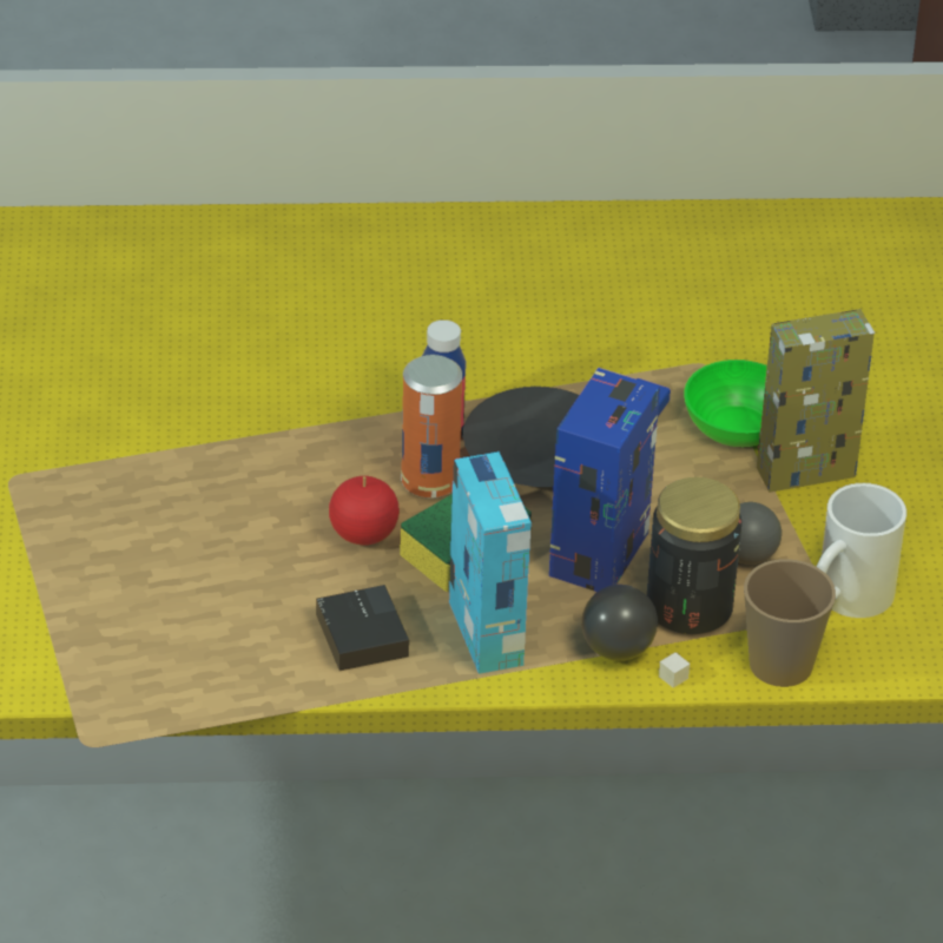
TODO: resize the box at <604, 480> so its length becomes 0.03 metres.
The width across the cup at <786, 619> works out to 0.07 metres.
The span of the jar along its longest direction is 0.14 metres.
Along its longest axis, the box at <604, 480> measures 0.2 metres.
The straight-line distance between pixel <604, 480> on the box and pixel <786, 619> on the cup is 0.2 metres.
